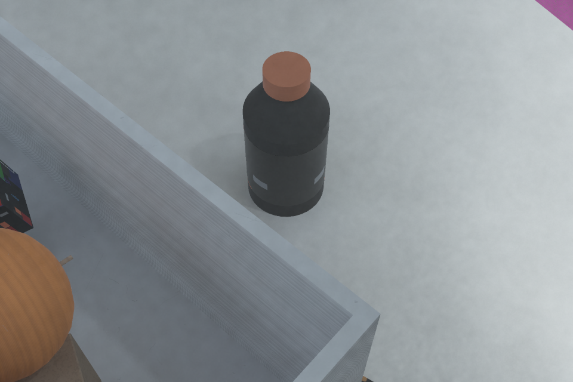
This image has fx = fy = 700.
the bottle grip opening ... 5.5 cm
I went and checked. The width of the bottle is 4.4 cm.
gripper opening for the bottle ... 4.4 cm
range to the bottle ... 35.7 cm
